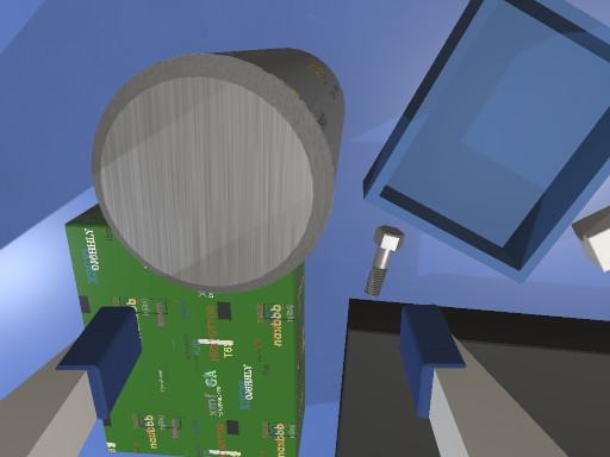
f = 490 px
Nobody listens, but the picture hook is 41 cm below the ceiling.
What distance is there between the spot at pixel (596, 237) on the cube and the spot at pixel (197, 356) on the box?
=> ~18.7 cm
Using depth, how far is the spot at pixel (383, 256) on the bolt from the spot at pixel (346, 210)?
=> ~2.9 cm
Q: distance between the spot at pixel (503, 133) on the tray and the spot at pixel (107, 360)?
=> ~18.8 cm
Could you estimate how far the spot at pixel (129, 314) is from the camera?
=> ~11.2 cm
